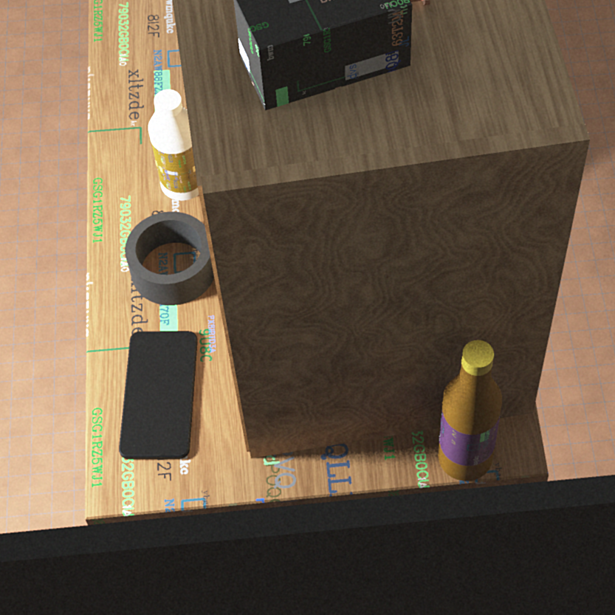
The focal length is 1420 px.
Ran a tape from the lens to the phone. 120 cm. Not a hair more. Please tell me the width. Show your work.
Depth = 120.0 cm, as given
Edge pixels: (124, 392), (192, 397)
Apparent span = sqrt((192 - 124)^2 + (397 - 392)^2) = 68 px
True span = depth * apparent span / focal length = 120.0 * 68 / 1420 = 5.7 cm
